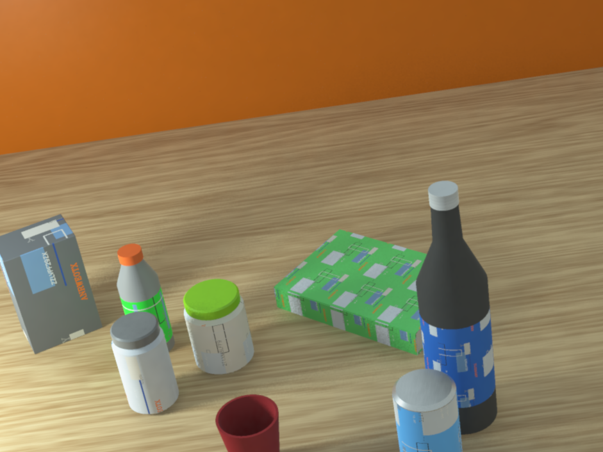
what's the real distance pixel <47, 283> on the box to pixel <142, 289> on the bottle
14 cm or so.
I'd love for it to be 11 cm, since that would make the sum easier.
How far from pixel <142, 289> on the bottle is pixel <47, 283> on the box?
Approximately 14 cm.
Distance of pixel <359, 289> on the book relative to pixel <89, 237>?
Roughly 48 cm.
